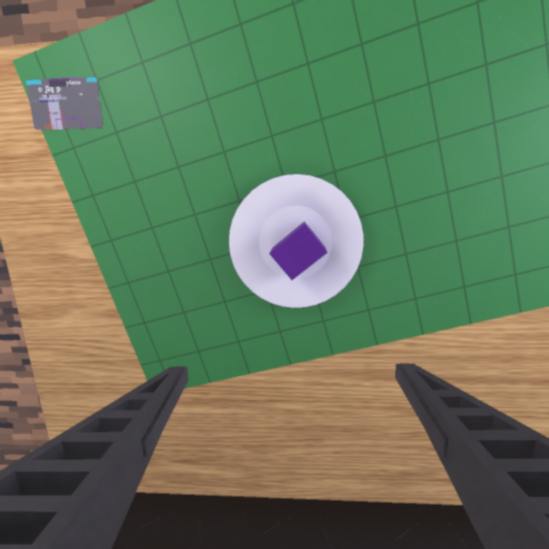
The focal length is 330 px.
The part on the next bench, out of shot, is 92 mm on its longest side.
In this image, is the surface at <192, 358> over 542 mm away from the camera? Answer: No.
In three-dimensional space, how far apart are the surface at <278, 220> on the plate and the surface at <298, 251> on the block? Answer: 56 mm.
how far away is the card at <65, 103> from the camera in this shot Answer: 386 mm.
